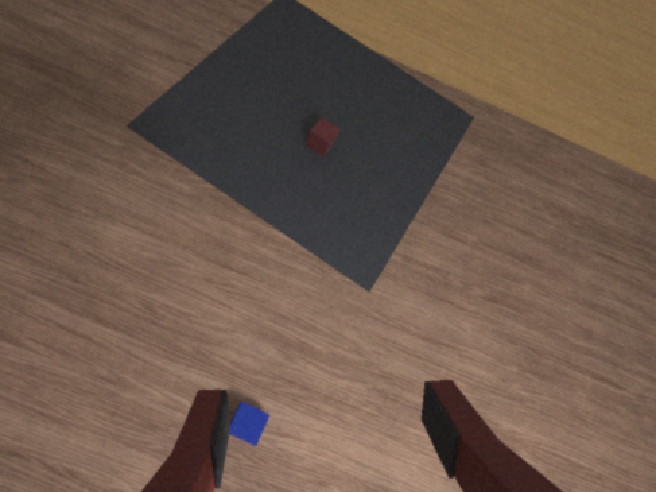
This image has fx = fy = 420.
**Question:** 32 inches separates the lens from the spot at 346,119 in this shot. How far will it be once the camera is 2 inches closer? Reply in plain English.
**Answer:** That would be 30 inches.

